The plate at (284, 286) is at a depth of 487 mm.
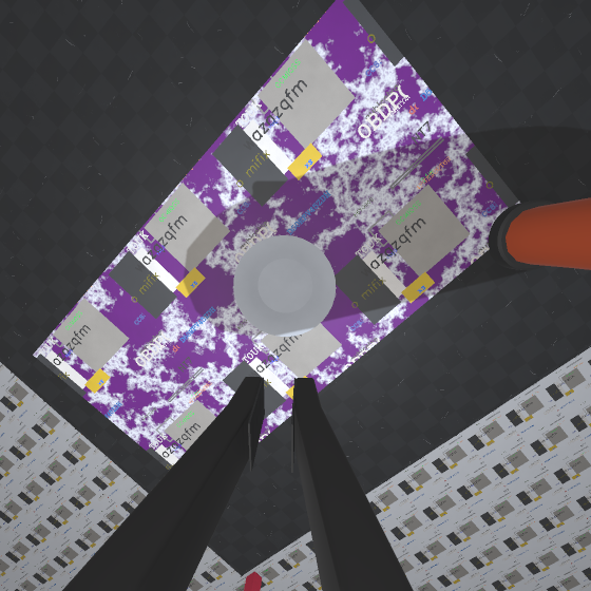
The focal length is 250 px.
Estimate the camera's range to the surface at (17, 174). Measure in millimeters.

476

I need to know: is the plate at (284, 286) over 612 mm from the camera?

No

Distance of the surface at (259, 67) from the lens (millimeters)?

425

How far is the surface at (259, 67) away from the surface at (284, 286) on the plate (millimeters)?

376

